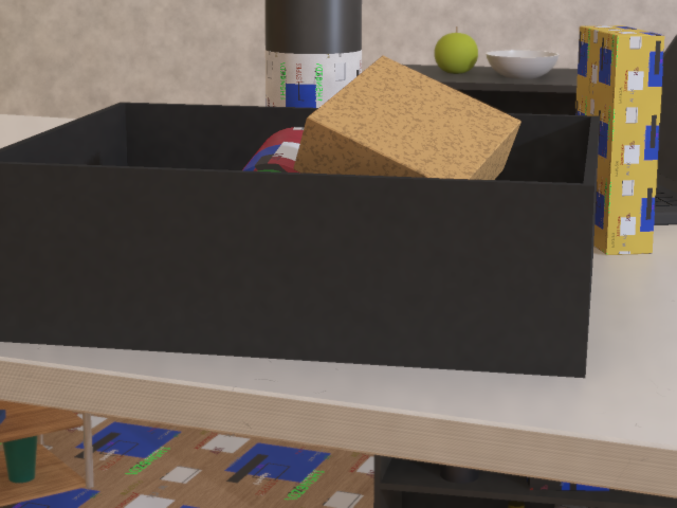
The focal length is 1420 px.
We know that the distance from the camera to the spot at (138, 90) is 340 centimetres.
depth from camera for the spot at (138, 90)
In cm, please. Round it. 340
